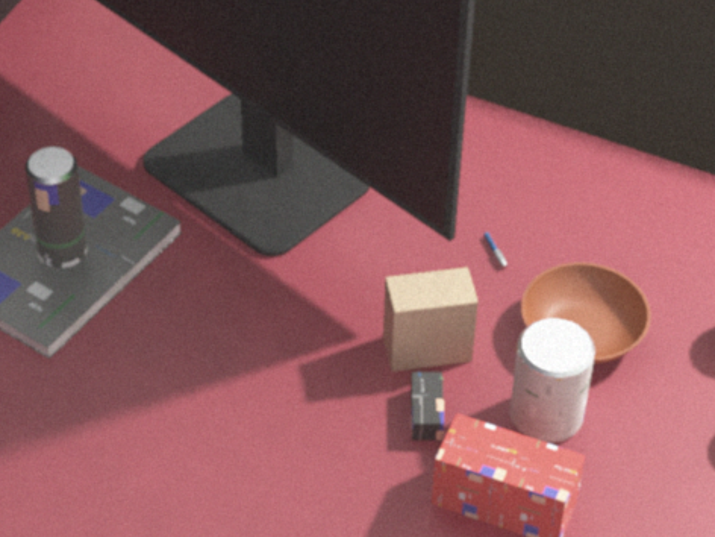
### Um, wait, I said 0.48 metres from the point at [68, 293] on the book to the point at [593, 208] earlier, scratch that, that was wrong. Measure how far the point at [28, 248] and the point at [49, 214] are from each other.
0.1 metres

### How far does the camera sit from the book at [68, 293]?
2.06 metres

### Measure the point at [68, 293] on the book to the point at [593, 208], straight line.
0.58 metres

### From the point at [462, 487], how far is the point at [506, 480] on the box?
0.05 metres

